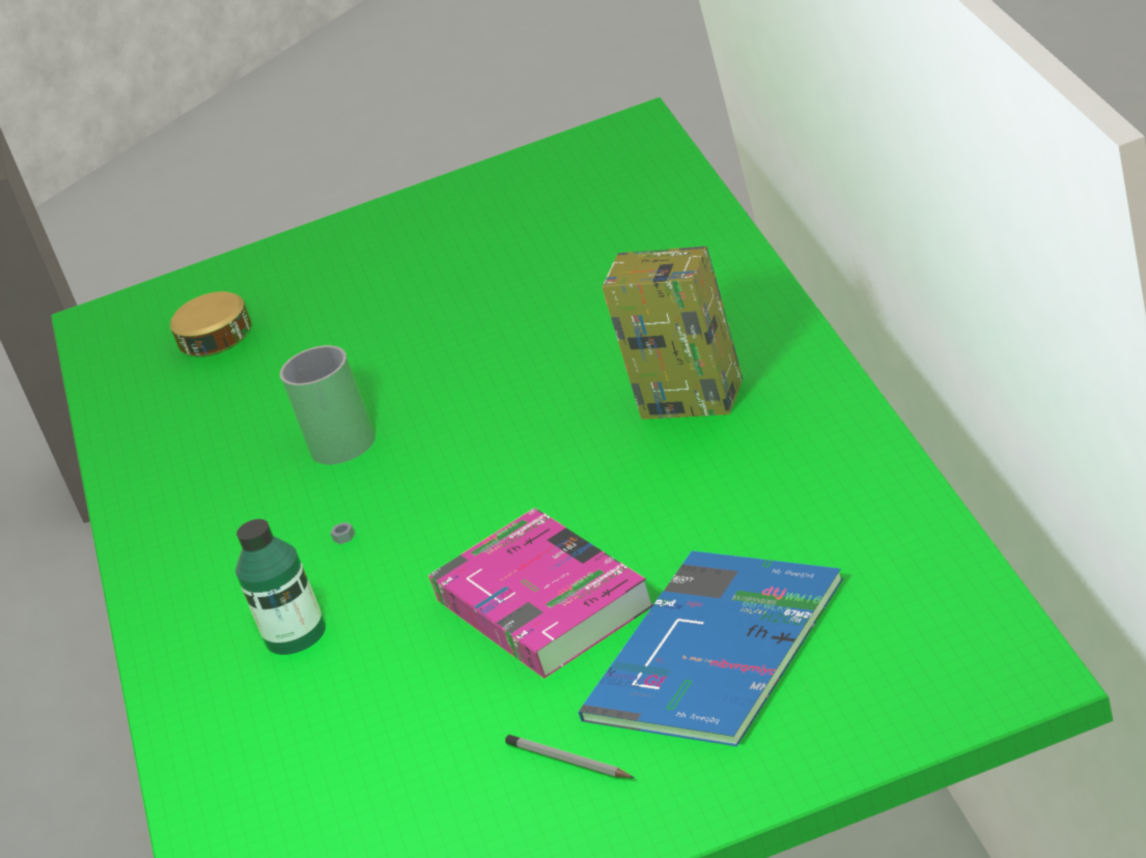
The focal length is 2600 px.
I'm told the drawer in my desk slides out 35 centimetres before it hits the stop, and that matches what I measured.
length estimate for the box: 17 centimetres
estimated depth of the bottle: 232 centimetres
